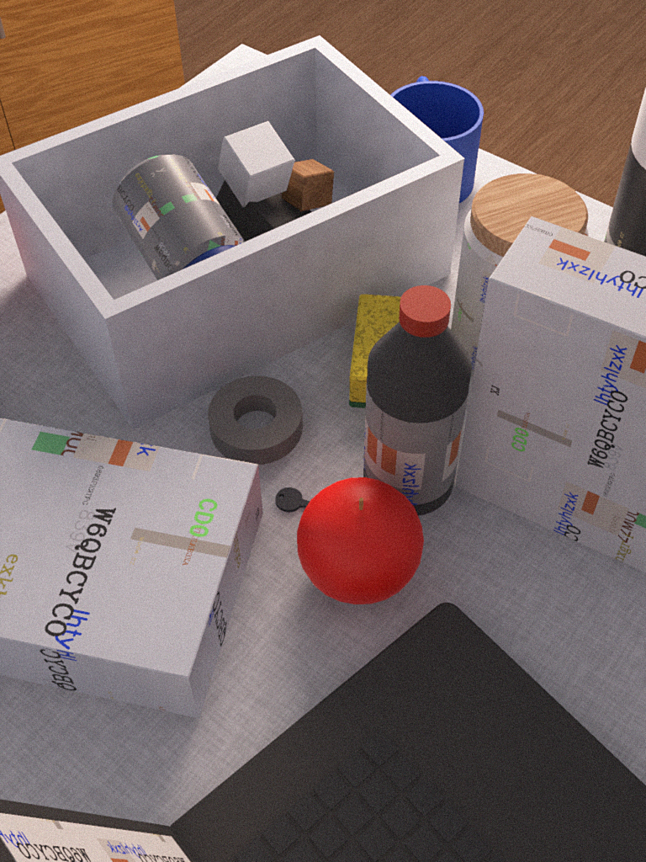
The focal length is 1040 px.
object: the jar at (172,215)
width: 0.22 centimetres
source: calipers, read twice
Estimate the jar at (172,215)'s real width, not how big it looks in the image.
Roughly 6.8 centimetres. The 0.22 centimetres figure must have the wrong number or unit.
